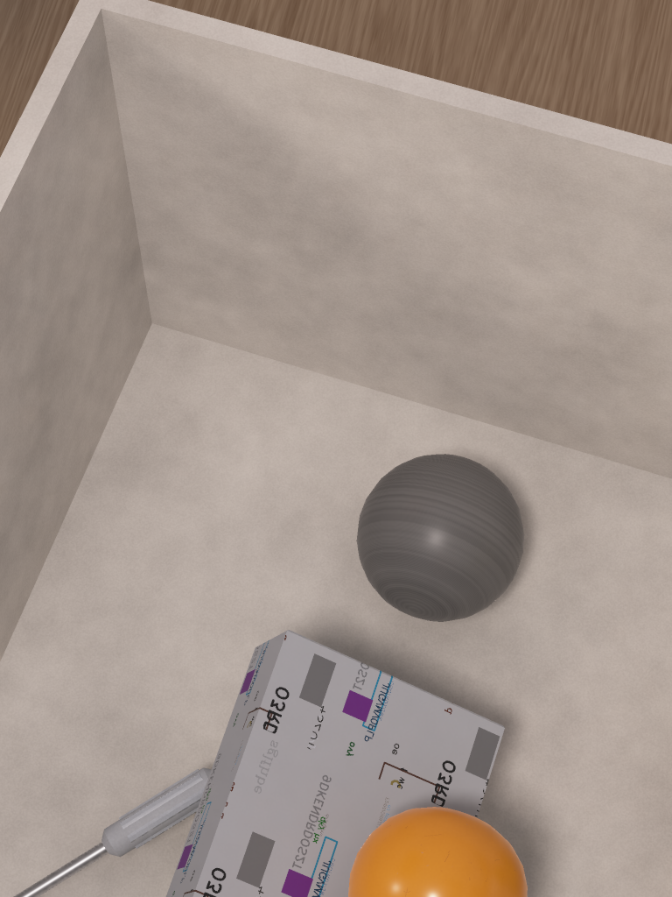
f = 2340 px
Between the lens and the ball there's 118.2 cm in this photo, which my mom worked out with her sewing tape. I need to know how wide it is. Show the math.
Distance = 118.2 cm (as stated)
Edges: (358, 549), (521, 526)
Apparent size = sqrt((521 - 358)^2 + (549 - 526)^2) = 165 px
True size = distance * apparent size / focal length = 118.2 * 165 / 2340 = 8.3 cm
